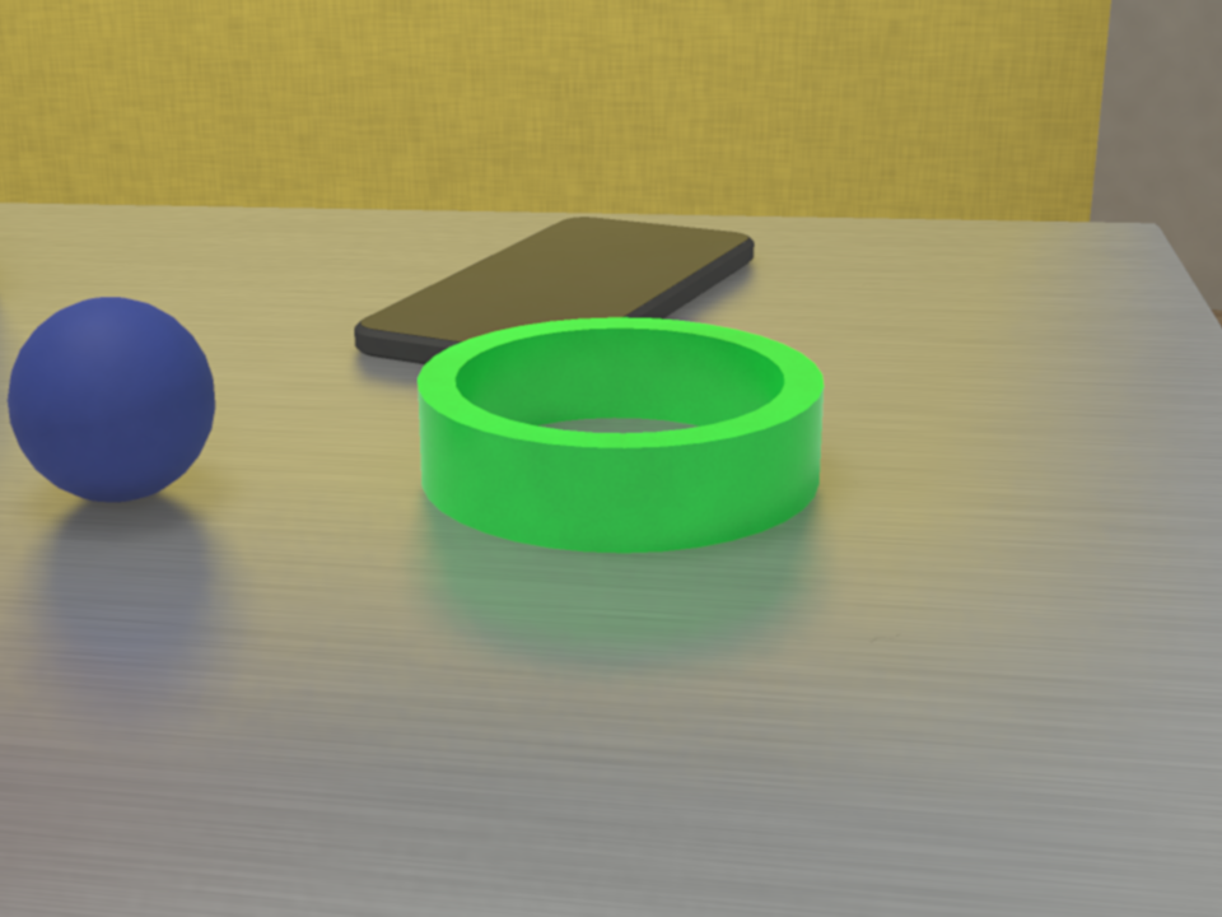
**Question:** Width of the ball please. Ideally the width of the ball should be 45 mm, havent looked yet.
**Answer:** 46 mm

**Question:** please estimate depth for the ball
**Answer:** 405 mm

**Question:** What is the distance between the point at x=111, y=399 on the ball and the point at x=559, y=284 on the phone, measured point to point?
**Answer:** 196 mm

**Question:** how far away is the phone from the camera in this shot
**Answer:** 563 mm

